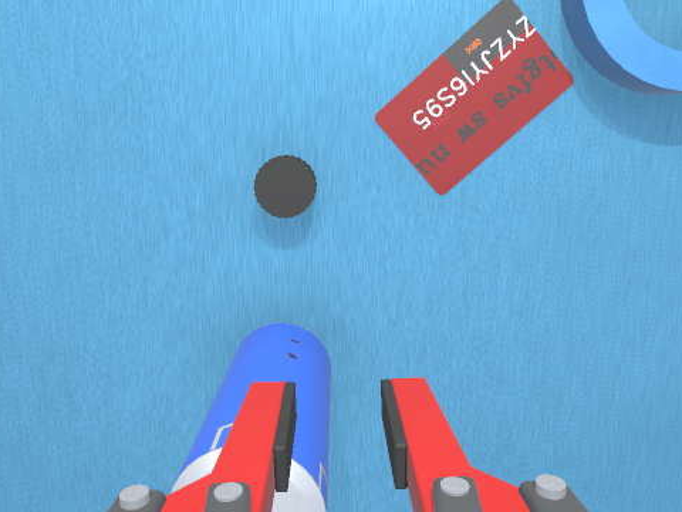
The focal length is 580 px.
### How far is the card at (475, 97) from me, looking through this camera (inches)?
11.4 in

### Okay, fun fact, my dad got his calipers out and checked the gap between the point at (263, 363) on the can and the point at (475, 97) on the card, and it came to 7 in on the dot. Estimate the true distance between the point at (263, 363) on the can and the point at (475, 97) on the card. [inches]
7 in

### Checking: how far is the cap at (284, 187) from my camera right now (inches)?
11.9 in

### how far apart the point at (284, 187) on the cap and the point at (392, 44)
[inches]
3.7 in

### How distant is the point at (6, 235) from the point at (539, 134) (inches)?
12 in

